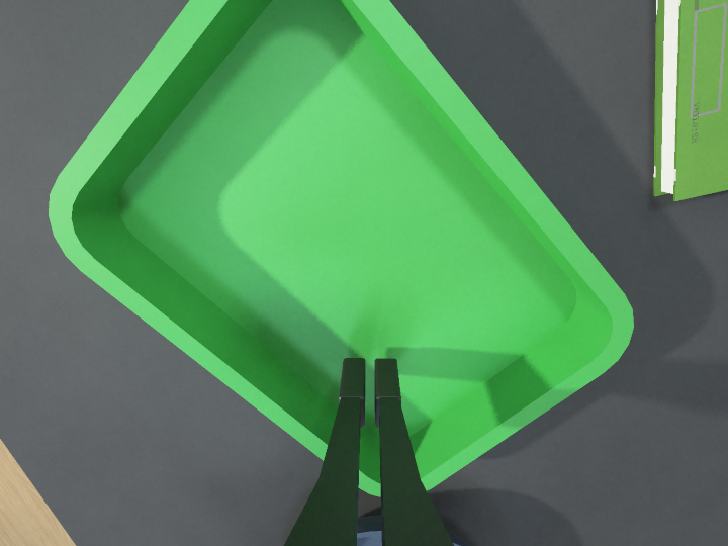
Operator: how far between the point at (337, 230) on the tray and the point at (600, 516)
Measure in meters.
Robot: 0.203 metres
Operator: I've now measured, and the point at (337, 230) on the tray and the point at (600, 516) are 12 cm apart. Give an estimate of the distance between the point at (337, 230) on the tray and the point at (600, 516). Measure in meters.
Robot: 0.12 metres
